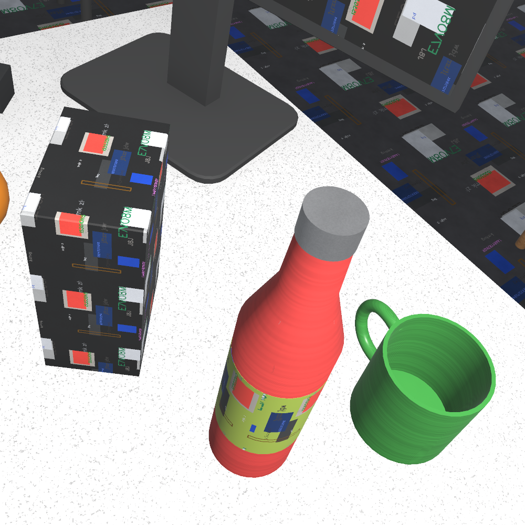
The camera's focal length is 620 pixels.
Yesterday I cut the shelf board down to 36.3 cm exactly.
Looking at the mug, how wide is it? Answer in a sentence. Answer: The span of the mug from edge to edge is 8.7 cm.
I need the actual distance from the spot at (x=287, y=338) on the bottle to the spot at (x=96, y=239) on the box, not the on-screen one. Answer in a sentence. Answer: Measured in 3D, the distance from the spot at (x=287, y=338) on the bottle to the spot at (x=96, y=239) on the box is 12.1 cm.
